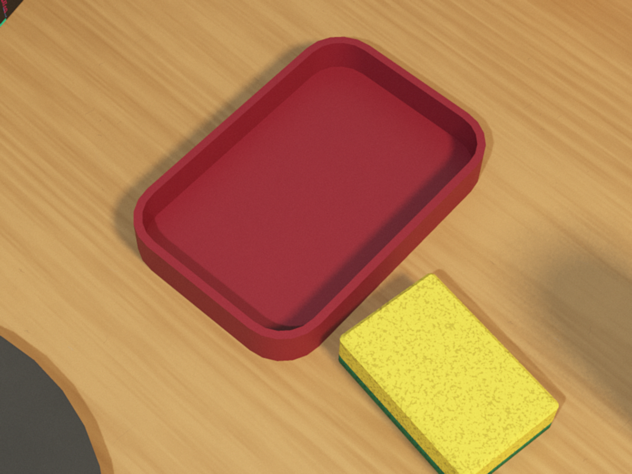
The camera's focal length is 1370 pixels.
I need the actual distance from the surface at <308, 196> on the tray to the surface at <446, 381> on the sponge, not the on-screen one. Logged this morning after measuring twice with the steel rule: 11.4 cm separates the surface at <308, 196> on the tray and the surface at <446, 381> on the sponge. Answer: 11.4 cm
